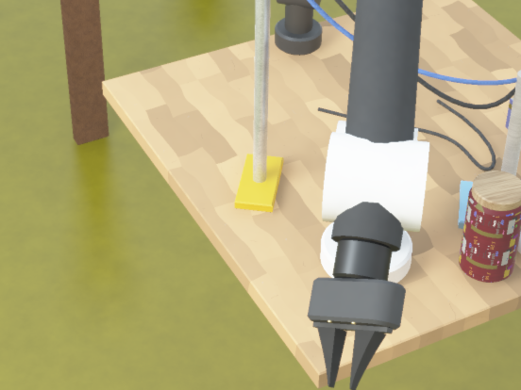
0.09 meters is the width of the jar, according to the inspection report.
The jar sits 2.05 meters from the camera.
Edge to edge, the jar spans 0.09 meters.
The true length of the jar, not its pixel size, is 0.19 meters.
